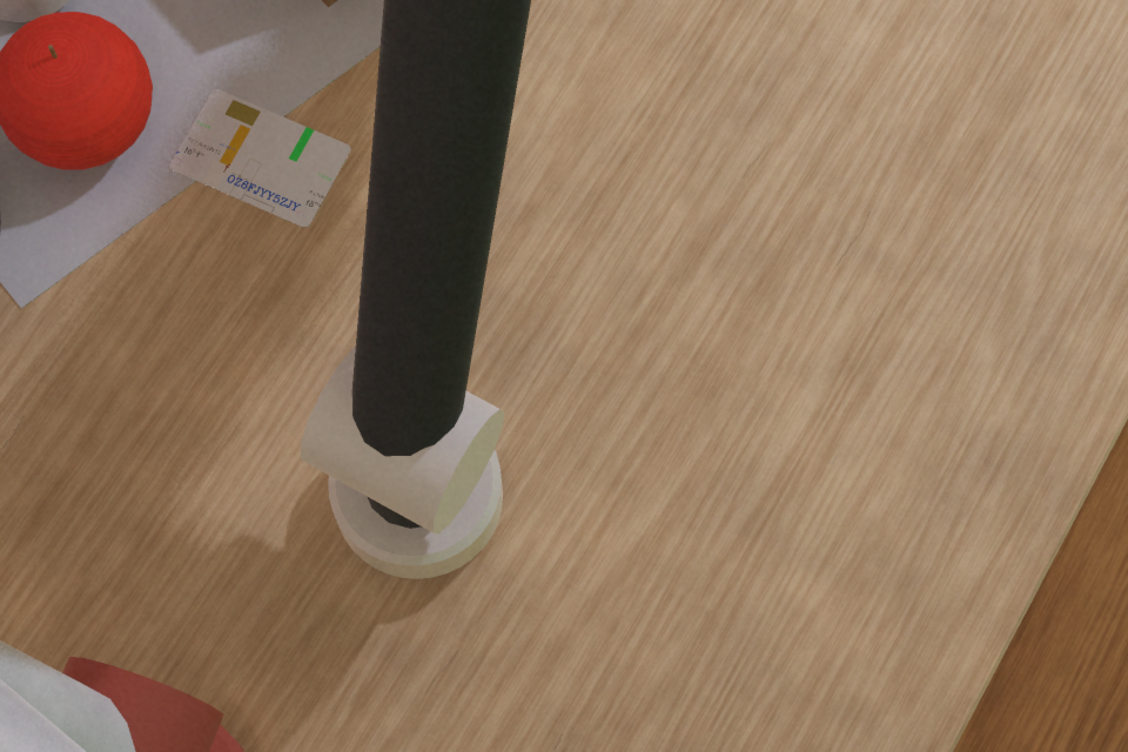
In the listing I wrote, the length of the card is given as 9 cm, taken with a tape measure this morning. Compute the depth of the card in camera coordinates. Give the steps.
Real size = 9.0 cm (your figure)
Endpoints: (192, 128), (329, 187)
Size in the image = sqrt((329 - 192)**2 + (187 - 128)**2) = 149 px
Focal length ~ 2060 px
Depth = focal length * real size / size in the image = 2060 * 9.0 / 149 = 124.4 cm
